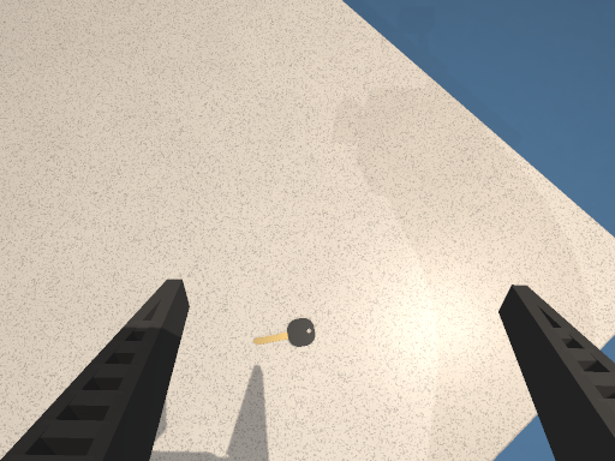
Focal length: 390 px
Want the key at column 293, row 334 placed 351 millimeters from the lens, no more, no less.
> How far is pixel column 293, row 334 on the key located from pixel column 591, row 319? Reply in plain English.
My estimate is 254 millimeters.
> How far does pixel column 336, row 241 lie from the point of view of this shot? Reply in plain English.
I'd estimate 360 millimeters.
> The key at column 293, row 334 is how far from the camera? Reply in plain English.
Roughly 333 millimeters.
